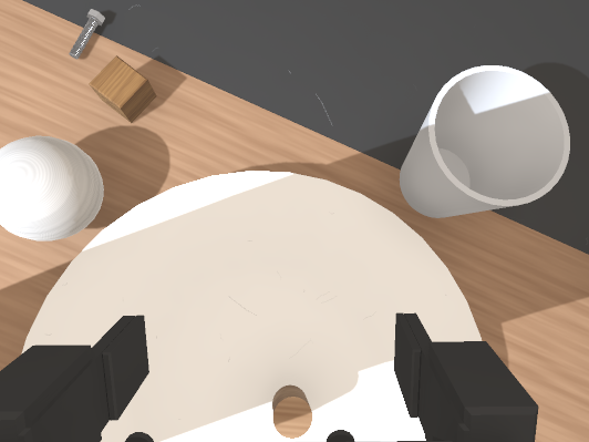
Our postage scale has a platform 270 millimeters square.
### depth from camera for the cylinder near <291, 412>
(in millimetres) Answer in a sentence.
It's 232 millimeters away.

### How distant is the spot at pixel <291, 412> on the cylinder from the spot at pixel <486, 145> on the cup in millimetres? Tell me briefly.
approx 189 millimeters

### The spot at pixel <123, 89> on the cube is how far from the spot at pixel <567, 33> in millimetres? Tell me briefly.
310 millimeters

